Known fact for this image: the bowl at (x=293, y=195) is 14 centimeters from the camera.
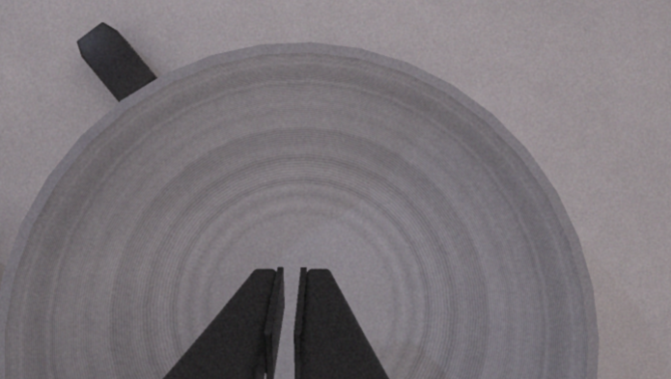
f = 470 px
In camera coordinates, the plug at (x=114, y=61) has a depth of 13.5 centimeters.
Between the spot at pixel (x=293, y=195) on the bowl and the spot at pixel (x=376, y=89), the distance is 4.2 centimeters.
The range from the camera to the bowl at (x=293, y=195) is 14 centimeters.
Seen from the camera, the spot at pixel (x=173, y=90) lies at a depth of 10.7 centimeters.
